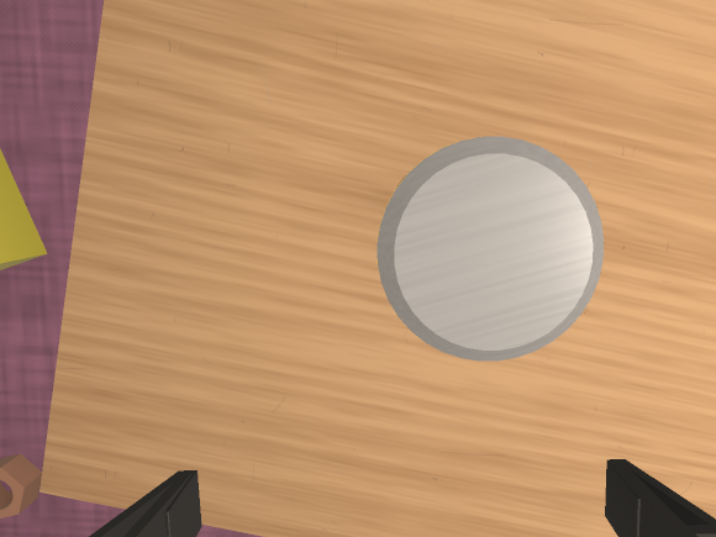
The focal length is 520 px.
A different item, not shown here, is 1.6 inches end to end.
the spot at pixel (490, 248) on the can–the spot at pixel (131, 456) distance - 9.6 inches
